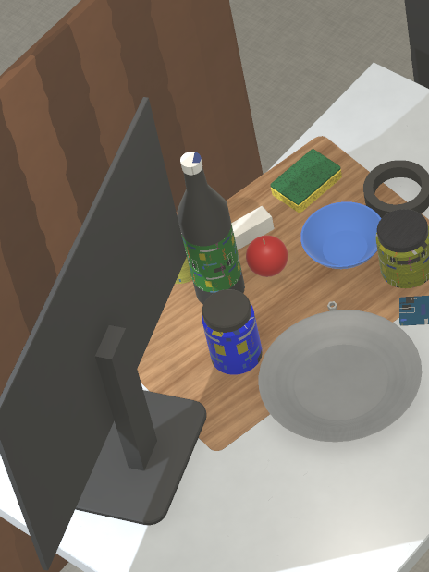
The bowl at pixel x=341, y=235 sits 3.81m from the camera.
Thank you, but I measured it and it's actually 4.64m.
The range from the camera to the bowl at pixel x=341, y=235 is 4.64m.
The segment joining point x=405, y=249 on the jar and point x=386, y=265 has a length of 0.07m.
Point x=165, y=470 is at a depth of 4.35m.
